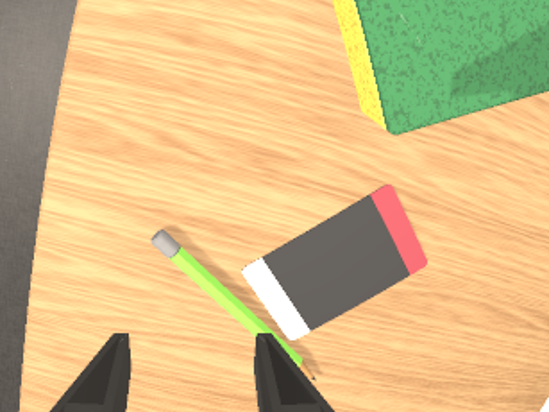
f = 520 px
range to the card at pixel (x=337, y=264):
26.3 centimeters
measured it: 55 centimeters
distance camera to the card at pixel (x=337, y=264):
55 centimeters
